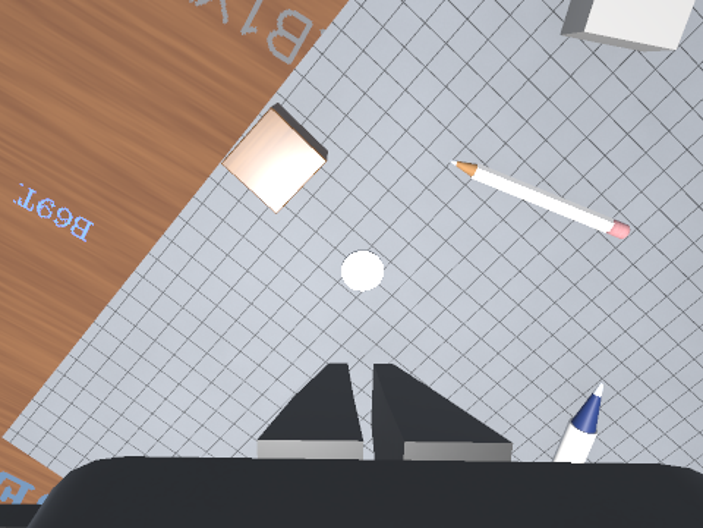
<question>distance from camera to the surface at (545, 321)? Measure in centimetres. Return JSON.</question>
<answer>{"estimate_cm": 29.1}</answer>
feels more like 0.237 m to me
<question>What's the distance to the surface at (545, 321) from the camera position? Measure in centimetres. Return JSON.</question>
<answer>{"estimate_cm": 29.1}</answer>
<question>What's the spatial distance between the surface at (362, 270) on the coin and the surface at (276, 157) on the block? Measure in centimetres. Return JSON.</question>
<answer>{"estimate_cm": 7.6}</answer>
